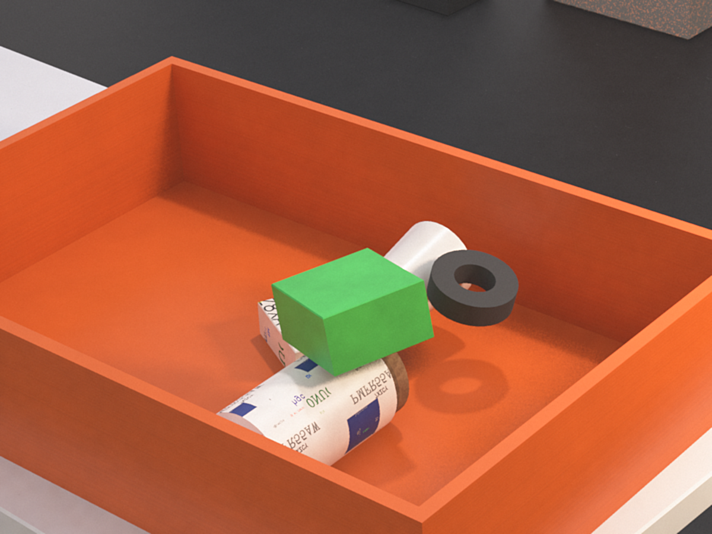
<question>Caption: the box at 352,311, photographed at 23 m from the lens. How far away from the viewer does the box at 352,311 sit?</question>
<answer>It looks closer to 1.4 m, so I'd double-check that 23 m.</answer>
